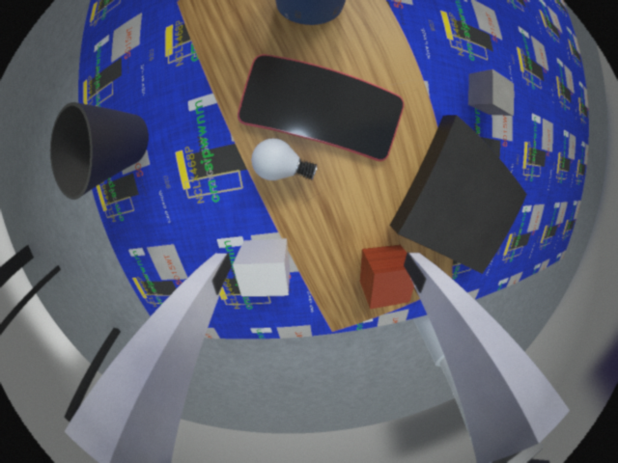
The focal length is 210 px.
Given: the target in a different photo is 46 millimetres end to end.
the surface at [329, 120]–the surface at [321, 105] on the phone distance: 16 millimetres
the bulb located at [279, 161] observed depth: 164 millimetres
